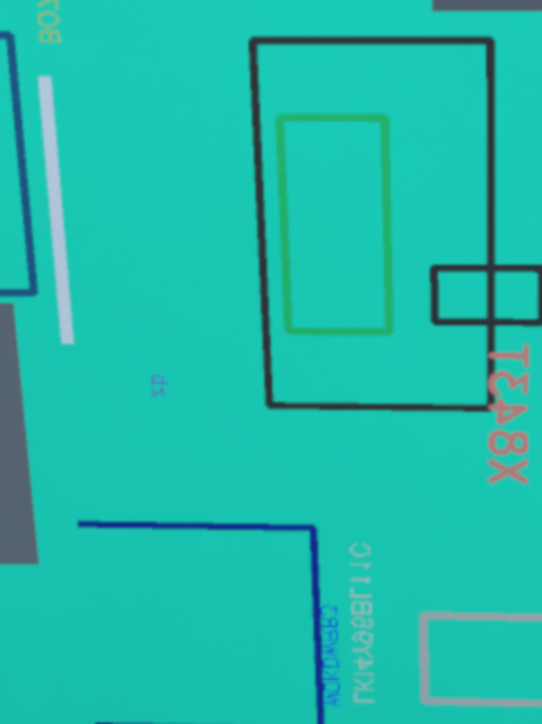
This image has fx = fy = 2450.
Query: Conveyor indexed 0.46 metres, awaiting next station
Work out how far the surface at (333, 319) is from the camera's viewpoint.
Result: around 0.355 metres
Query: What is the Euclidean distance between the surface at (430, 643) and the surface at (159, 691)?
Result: around 0.044 metres
